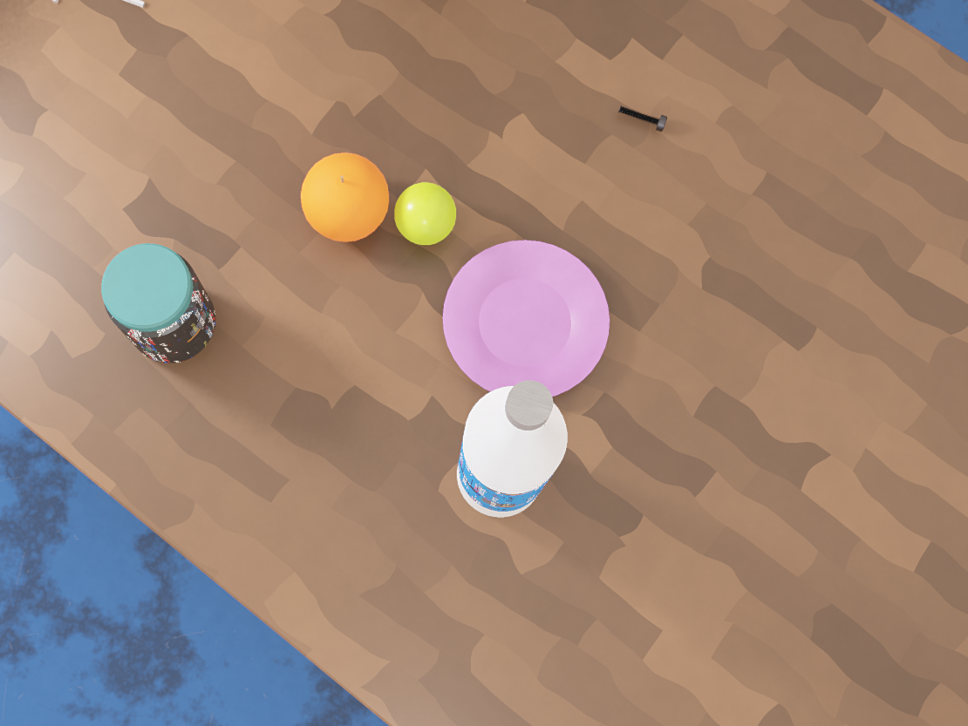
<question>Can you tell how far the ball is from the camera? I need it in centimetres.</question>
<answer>approximately 105.2 cm</answer>
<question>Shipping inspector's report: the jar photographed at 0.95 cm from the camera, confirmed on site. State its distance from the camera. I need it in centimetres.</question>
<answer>I think there's been a mix-up: it looks like 97.4 cm, not 0.95 cm.</answer>
